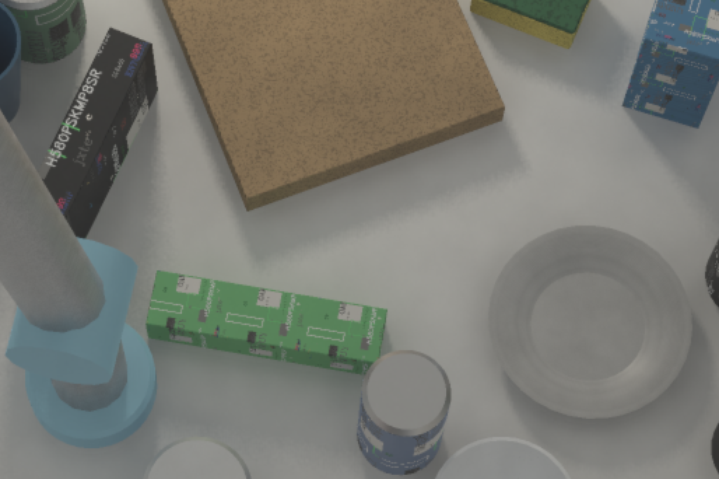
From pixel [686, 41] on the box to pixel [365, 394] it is 0.37 metres.
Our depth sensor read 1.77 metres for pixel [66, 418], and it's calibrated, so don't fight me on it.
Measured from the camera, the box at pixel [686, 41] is 1.79 metres away.
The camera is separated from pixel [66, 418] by 1.77 metres.
